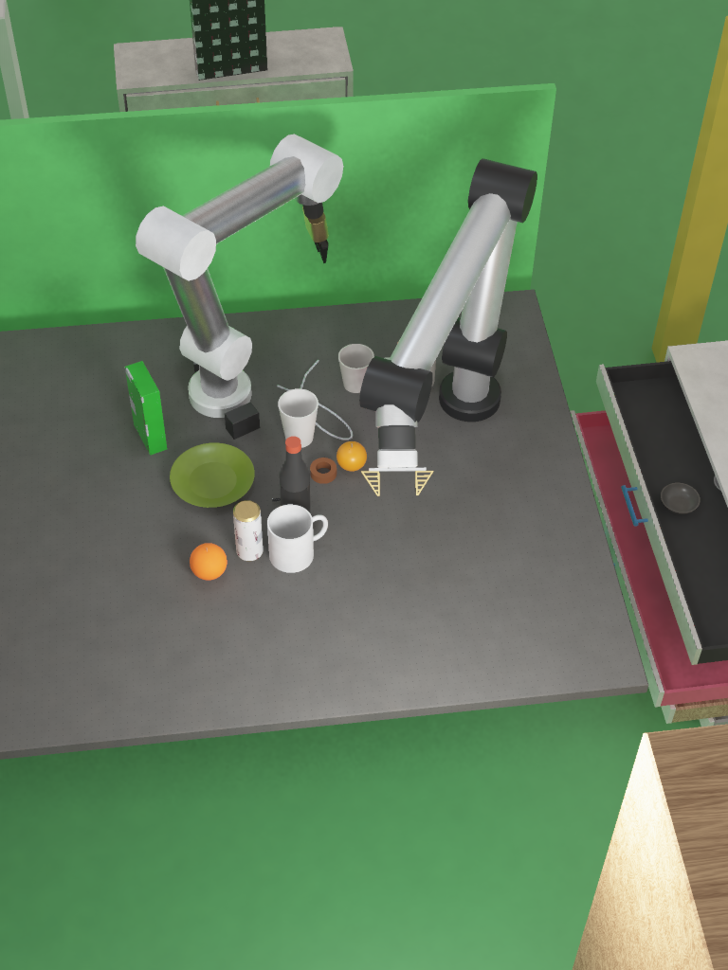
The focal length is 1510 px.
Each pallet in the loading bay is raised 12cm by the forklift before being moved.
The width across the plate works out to 17cm.
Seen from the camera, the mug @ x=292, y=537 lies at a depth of 303cm.
